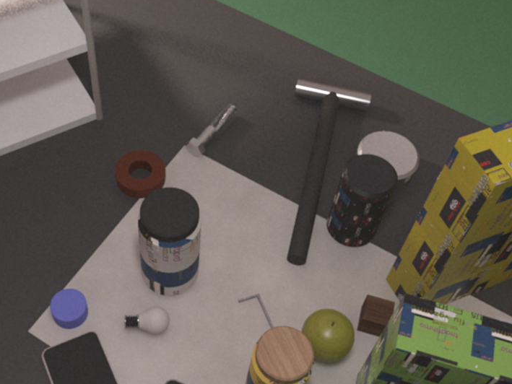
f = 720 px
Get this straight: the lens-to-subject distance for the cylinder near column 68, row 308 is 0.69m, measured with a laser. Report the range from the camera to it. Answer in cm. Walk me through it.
Depth ≈ 69.0 cm (from the question)
So the depth is 69.0 cm.
